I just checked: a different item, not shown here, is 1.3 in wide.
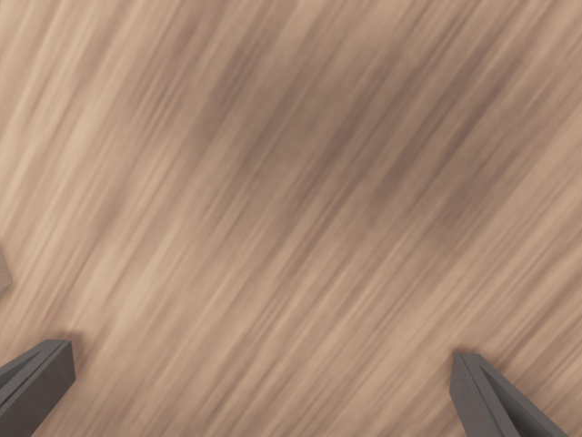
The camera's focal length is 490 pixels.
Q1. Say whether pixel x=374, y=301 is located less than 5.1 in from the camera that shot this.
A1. Yep

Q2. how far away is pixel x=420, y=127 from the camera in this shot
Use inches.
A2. About 3.6 in

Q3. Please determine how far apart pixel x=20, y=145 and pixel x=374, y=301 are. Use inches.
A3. About 3.1 in

